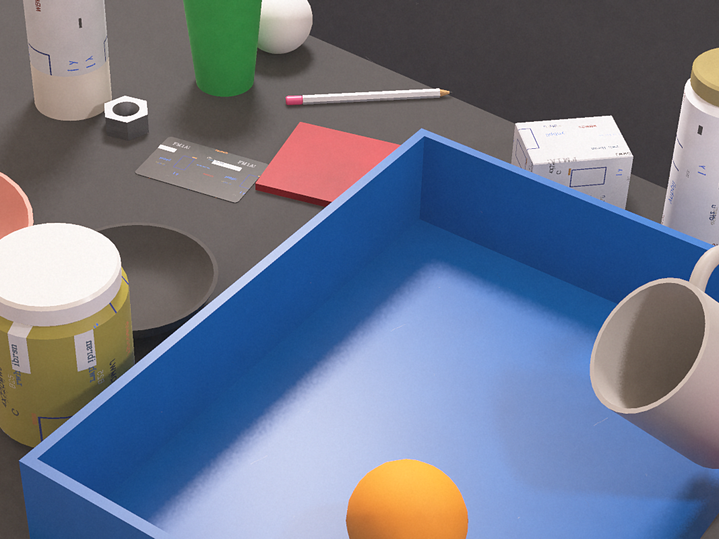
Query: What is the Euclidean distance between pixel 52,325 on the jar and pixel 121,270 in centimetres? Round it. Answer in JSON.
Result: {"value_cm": 7}
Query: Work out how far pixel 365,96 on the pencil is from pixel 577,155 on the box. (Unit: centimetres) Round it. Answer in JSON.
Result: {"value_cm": 21}
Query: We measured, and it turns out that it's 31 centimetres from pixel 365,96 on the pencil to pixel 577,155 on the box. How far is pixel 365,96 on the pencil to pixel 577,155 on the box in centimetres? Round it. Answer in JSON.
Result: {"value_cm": 31}
